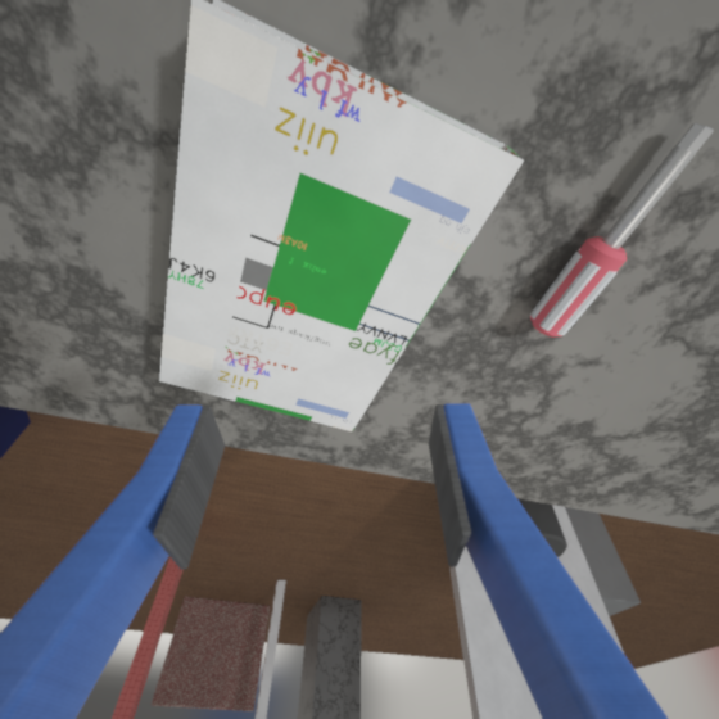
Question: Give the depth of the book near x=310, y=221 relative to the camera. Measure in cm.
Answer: 19.1

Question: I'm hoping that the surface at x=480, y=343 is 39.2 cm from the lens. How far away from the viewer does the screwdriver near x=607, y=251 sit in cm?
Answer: 20.5

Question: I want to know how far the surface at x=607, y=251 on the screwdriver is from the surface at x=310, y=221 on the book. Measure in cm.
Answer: 15.7

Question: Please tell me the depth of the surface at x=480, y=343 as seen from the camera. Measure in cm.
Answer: 27.5

